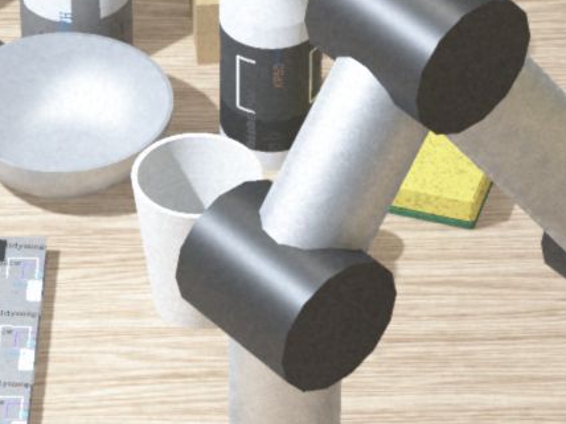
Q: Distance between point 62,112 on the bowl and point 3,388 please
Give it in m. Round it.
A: 0.3
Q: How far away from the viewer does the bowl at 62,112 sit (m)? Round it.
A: 2.5
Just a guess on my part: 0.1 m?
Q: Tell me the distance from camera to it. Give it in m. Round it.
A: 2.5
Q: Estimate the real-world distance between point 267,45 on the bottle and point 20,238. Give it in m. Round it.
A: 0.2
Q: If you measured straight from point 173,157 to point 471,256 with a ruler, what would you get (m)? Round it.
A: 0.2
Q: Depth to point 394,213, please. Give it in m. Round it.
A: 2.5
